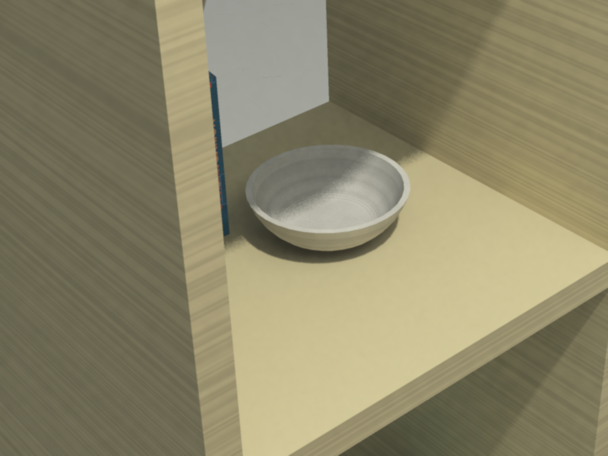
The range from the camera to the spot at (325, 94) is 1373 millimeters.
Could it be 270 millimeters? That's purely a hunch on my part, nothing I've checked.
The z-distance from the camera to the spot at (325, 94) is 1373 millimeters.
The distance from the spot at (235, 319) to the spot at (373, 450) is 315 millimeters.
